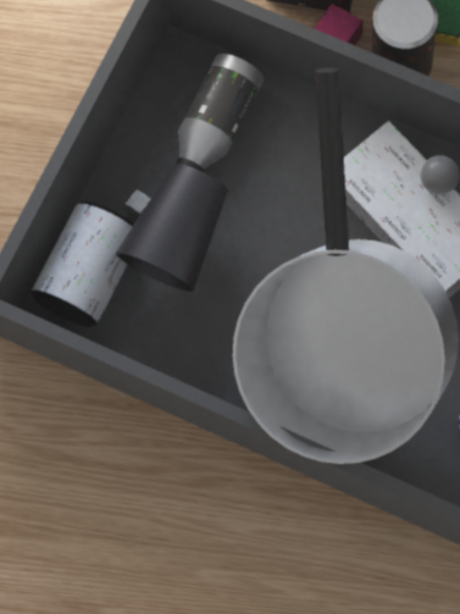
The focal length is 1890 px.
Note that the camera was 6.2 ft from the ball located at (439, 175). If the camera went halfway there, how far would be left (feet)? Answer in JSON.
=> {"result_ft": 3.1}
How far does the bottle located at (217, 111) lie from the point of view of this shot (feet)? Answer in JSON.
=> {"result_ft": 6.4}
